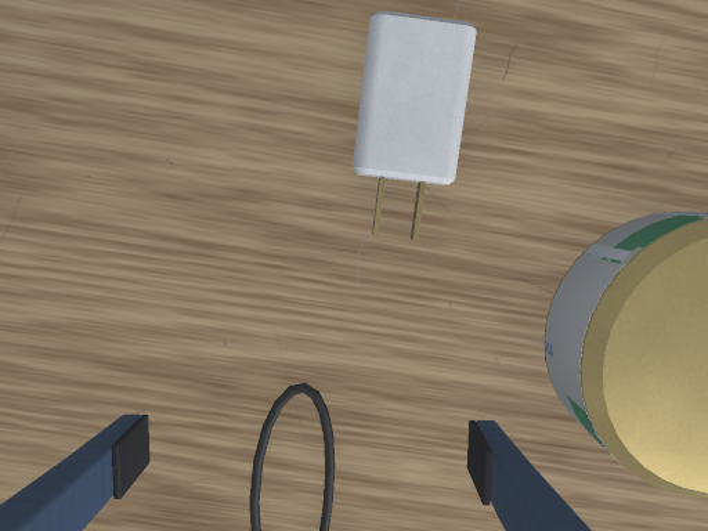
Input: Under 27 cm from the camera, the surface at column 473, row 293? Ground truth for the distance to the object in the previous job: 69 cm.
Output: Yep.
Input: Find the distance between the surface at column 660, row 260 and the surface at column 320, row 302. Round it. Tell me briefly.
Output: ~10 cm
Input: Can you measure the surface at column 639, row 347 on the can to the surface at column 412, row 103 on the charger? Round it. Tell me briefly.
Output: Looks like 9 cm.
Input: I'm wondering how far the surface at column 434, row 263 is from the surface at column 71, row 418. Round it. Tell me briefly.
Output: 14 cm or so.
